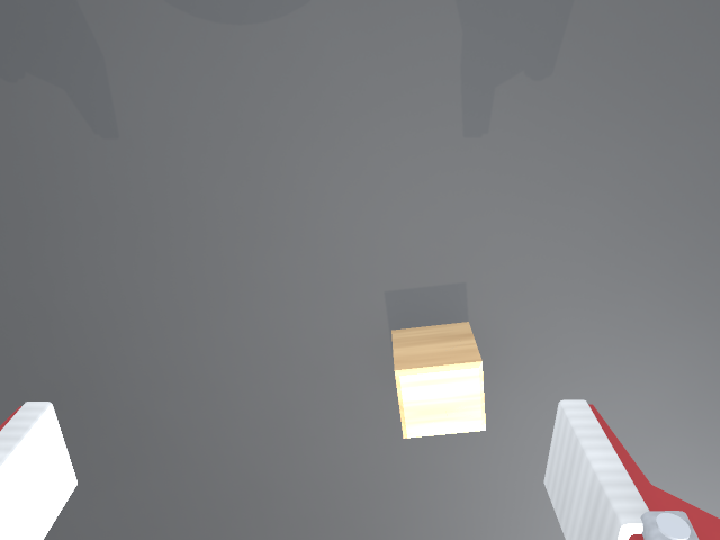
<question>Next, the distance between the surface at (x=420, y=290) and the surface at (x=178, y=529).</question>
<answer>170 millimetres</answer>
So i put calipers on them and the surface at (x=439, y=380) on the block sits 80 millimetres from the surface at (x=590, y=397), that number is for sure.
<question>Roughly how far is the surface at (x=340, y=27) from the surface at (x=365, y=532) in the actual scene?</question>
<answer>221 millimetres</answer>
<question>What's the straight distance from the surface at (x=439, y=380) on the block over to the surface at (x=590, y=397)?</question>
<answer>80 millimetres</answer>
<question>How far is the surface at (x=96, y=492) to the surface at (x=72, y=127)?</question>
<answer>168 millimetres</answer>
